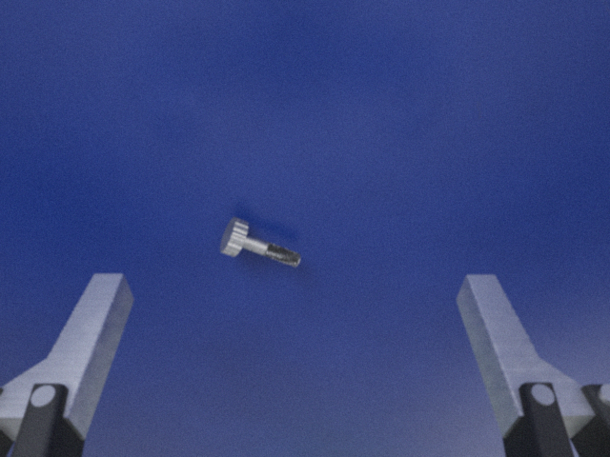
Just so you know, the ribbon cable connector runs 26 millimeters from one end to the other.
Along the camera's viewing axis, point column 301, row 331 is 223 millimeters out.
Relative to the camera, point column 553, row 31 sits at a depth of 123 millimeters.
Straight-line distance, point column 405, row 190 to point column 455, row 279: 60 millimeters.
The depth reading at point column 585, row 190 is 163 millimeters.
